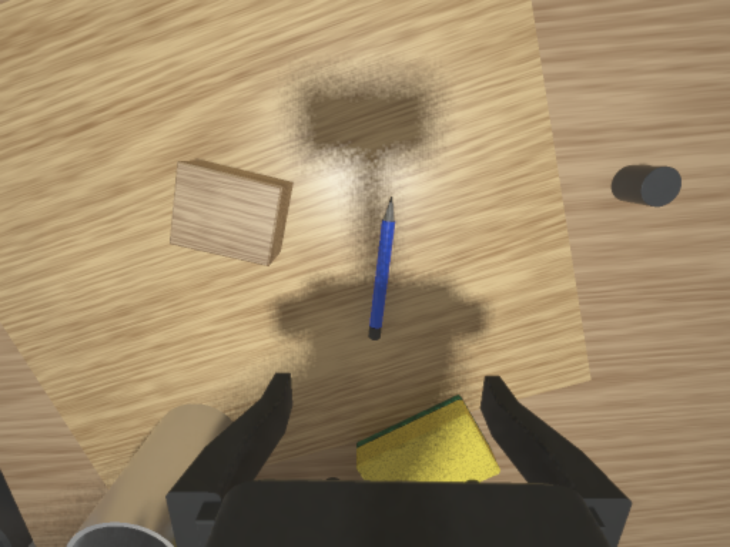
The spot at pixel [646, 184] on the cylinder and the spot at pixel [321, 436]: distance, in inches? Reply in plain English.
A straight line from the spot at pixel [646, 184] on the cylinder to the spot at pixel [321, 436] would be 12.1 inches long.
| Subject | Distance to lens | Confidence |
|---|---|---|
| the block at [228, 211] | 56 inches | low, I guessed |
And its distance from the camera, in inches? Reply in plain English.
The block at [228, 211] is at a depth of 9.3 inches.
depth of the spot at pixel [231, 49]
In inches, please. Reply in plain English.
In camera coordinates, the spot at pixel [231, 49] has a depth of 9.8 inches.
